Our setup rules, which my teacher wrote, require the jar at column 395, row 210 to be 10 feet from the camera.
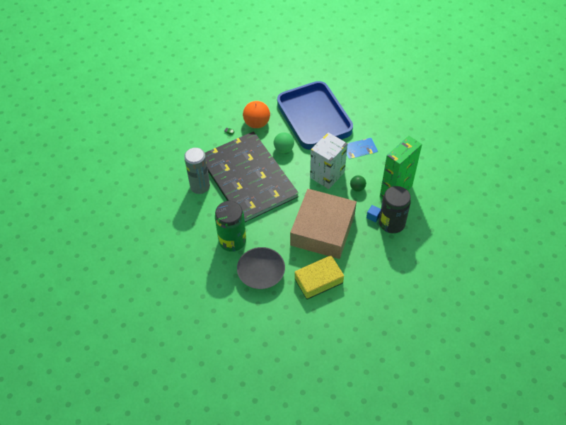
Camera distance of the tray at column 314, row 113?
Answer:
About 6.6 feet.
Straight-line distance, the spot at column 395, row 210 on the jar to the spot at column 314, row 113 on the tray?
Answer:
About 1.5 feet.
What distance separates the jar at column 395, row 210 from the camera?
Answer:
About 5.6 feet.
